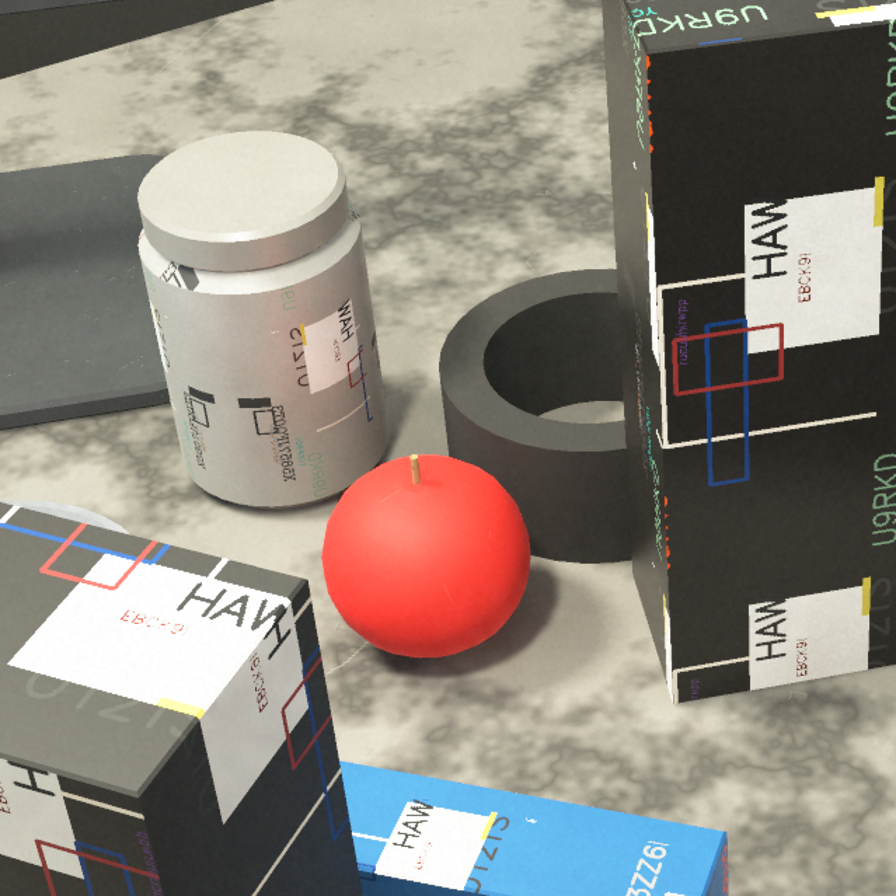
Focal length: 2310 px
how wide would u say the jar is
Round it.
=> 7 centimeters
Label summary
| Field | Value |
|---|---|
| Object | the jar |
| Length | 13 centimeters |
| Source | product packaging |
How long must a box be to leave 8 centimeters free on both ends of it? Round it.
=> 29 centimeters
